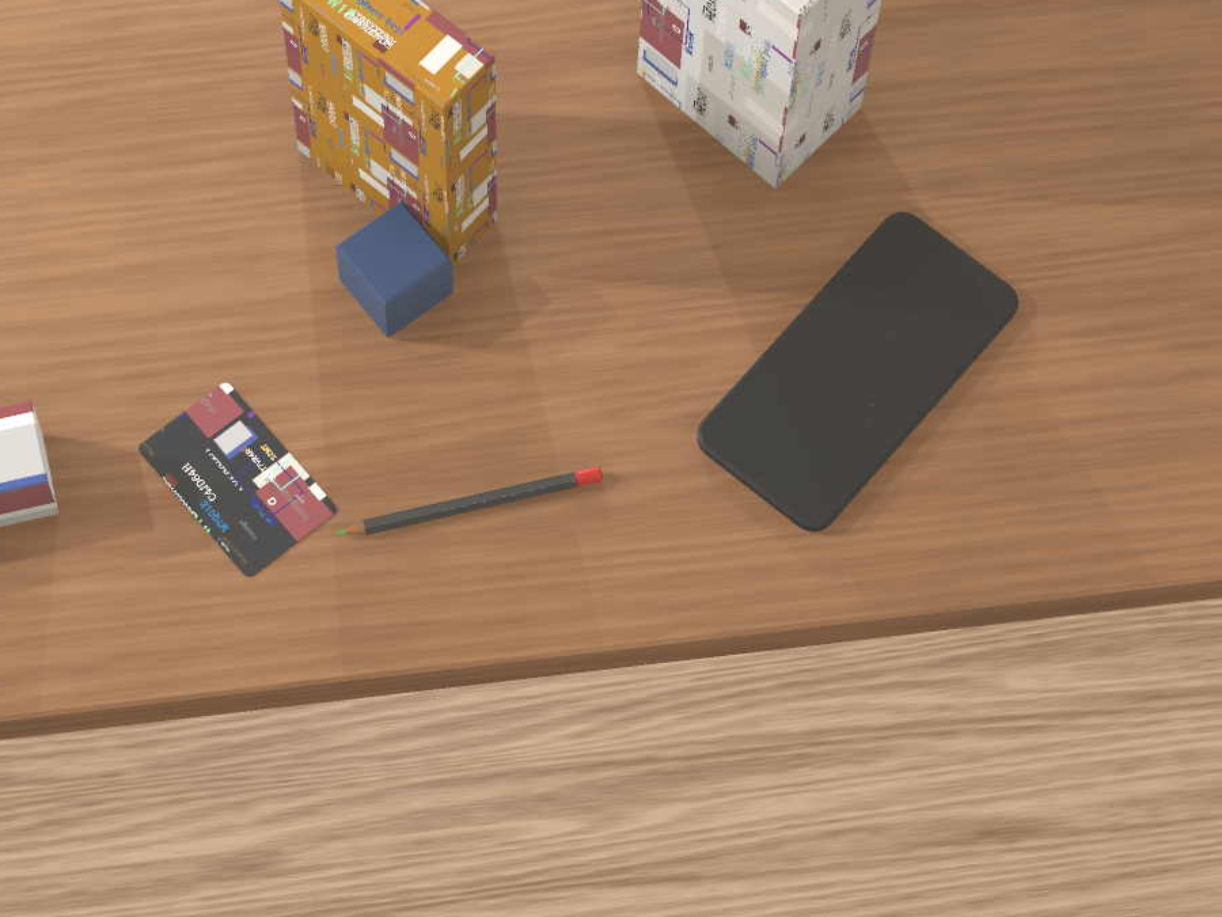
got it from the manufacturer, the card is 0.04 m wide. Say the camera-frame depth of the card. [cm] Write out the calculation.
Actual span ≈ 4.0 cm (given)
Edge pixels: (195, 515), (279, 443)
Apparent span = √((279 − 195)² + (515 − 443)²) = 111 px
Focal length ≈ 3440 px
Distance = focal length × actual span / apparent span = 3440 × 4.0 / 111 = 124.0 cm
